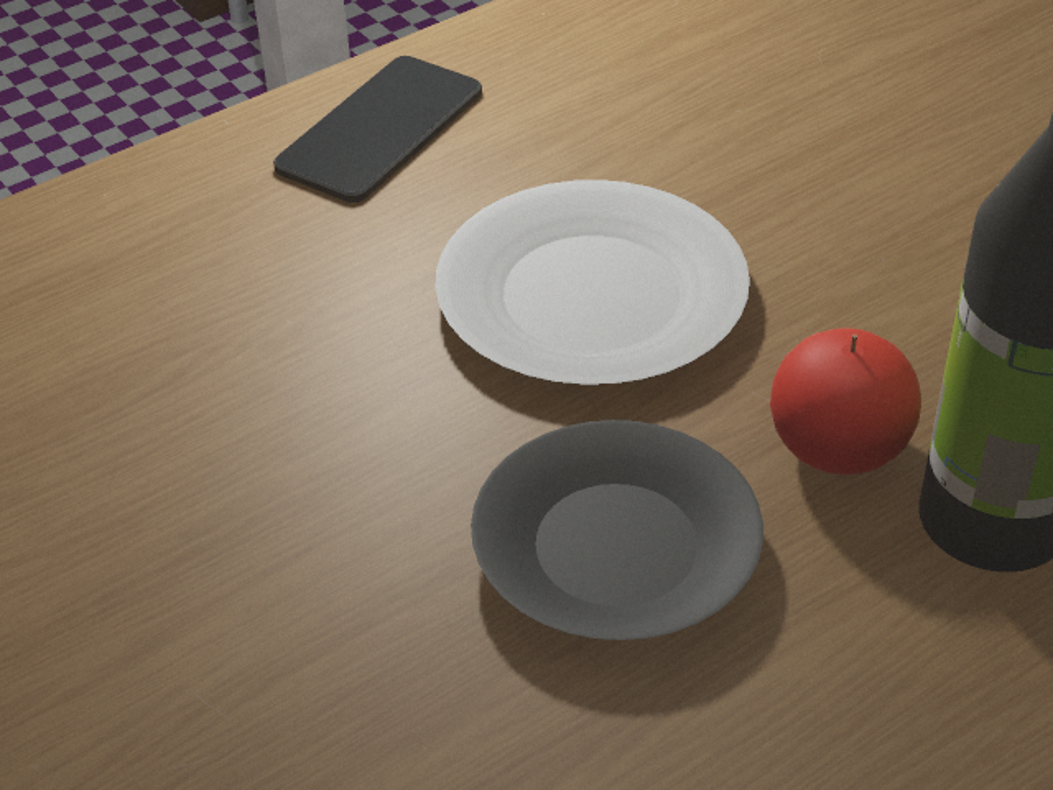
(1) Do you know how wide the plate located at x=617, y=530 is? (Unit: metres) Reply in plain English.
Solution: Around 0.145 m across.
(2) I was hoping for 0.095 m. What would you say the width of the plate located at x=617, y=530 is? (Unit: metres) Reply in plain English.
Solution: 0.145 m, roughly.
